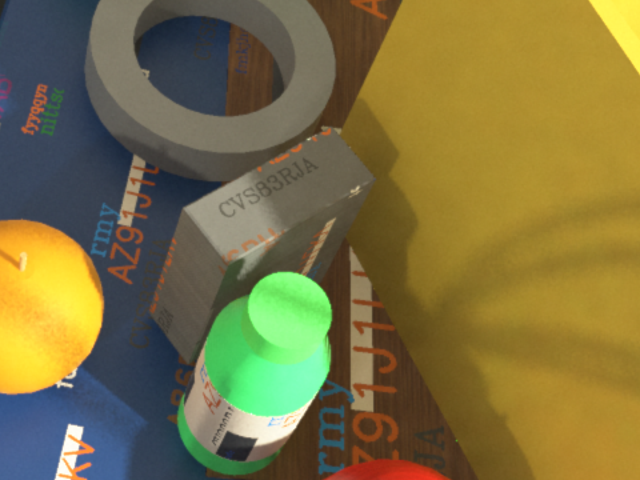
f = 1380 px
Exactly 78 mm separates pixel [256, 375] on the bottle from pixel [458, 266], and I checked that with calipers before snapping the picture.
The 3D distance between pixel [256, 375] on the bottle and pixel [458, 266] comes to 78 mm.
